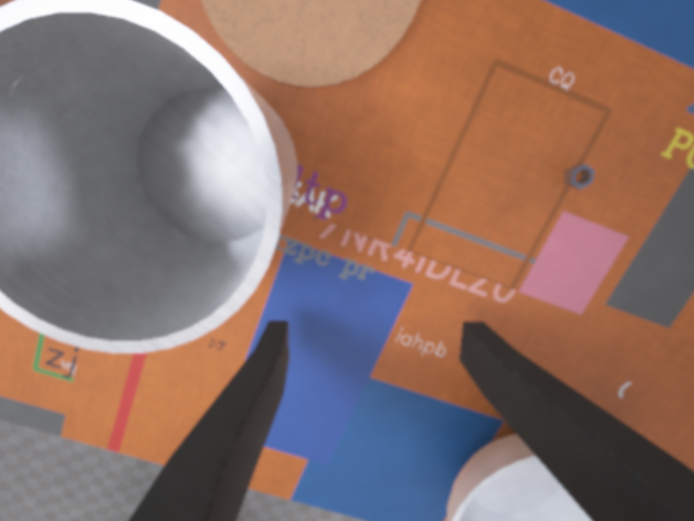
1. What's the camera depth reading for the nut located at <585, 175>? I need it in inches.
approx. 6.6 inches
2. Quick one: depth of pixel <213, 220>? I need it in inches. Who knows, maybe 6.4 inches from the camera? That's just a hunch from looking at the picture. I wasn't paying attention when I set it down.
approx. 6.1 inches
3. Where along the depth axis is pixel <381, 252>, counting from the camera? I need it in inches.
approx. 6.8 inches
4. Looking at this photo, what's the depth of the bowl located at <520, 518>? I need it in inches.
approx. 8.9 inches
